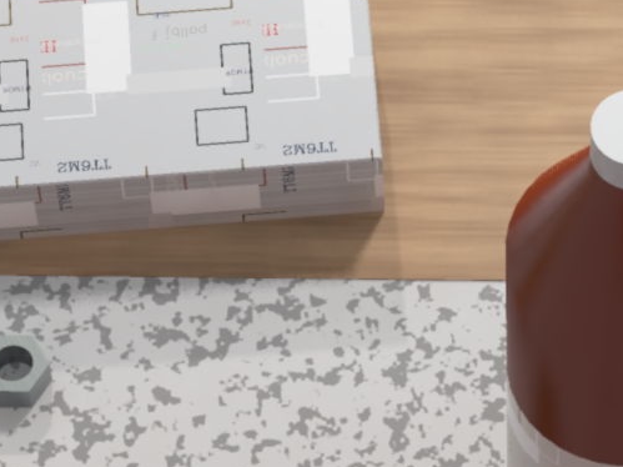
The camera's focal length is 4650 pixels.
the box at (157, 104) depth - 1.9 metres
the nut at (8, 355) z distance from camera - 1.9 metres
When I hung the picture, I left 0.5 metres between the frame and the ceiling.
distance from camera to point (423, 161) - 1.9 metres
